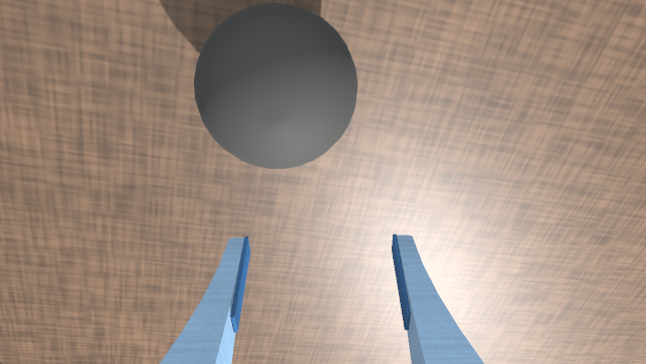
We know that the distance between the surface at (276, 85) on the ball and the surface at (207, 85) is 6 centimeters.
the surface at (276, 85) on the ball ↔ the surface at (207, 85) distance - 6 centimeters
